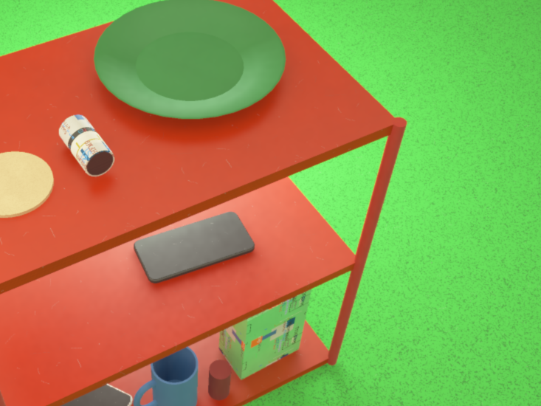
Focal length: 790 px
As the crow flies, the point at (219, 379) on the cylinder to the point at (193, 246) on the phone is 21.6 cm.
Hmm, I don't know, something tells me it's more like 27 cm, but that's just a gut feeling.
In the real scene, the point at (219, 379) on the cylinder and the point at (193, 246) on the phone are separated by 21.6 cm, point to point.
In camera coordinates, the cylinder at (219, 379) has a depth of 112.4 cm.
